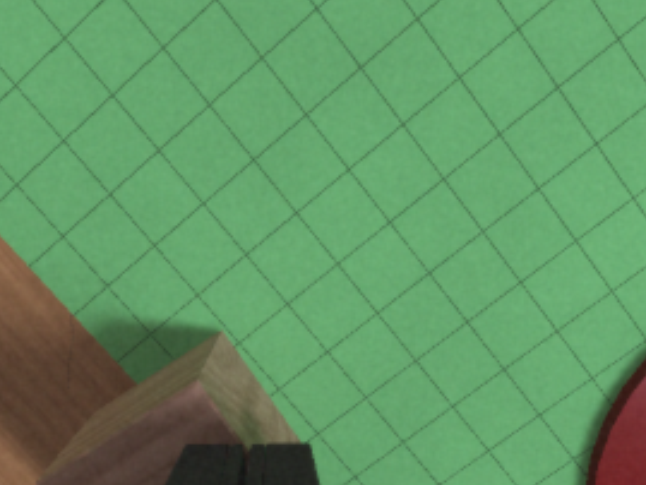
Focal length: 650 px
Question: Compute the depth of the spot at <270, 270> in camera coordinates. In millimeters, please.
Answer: 131

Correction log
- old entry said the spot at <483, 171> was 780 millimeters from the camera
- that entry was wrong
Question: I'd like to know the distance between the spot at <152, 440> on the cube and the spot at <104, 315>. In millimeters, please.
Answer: 40

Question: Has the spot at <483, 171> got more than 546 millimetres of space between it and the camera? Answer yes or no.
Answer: No

